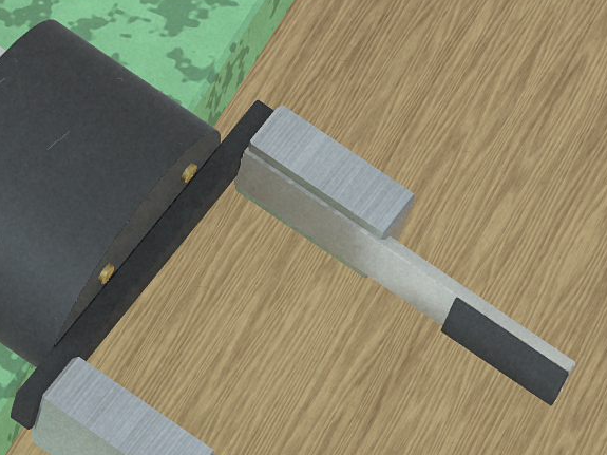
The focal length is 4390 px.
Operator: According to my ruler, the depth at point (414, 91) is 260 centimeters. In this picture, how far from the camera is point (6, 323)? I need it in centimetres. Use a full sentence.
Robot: Point (6, 323) sits 102.2 centimetres from the camera.
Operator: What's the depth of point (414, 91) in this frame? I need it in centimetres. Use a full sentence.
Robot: Measured from the camera, point (414, 91) is 260 centimetres away.
